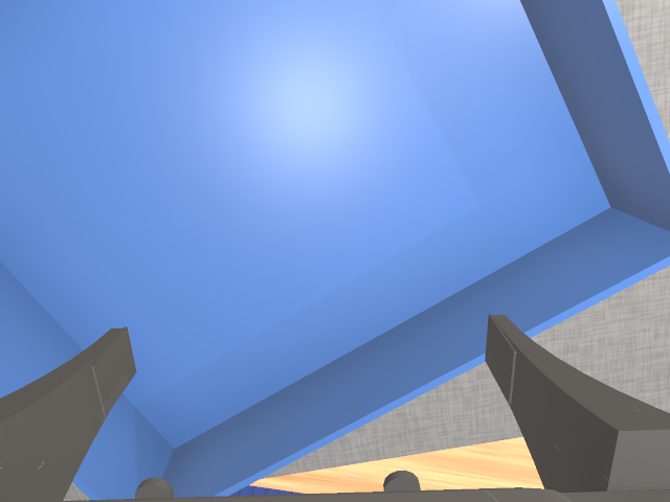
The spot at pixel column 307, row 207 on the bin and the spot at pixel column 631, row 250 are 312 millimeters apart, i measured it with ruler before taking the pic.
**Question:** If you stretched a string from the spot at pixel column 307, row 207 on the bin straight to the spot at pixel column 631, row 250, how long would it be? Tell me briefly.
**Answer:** 312 millimeters

